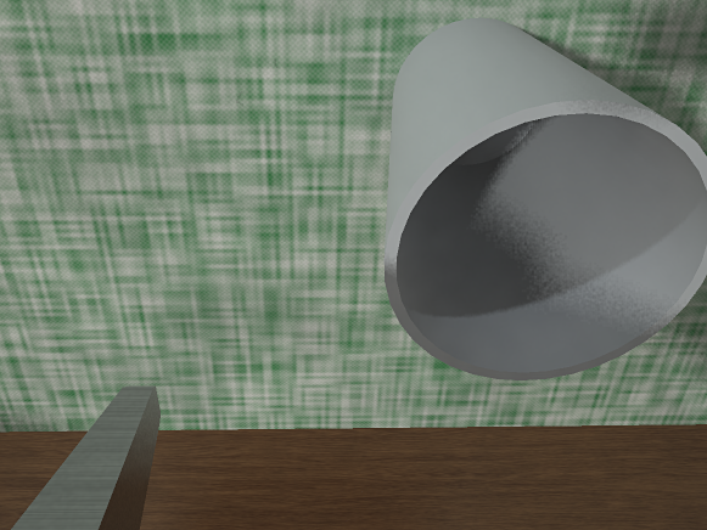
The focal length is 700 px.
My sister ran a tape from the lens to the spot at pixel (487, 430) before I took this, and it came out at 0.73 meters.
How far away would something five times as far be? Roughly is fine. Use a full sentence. Going by the figure you gave, it's 3.65 meters.
